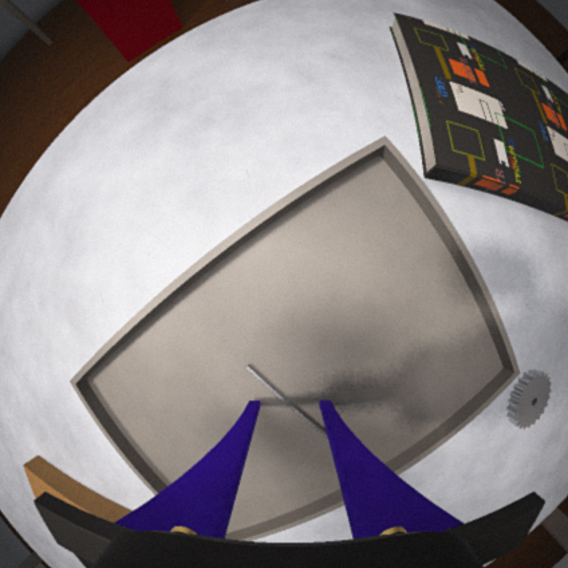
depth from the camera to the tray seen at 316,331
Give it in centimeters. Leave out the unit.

13.3

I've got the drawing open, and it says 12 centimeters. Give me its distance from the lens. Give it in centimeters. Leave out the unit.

12

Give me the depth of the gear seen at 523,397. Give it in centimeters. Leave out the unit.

10.5

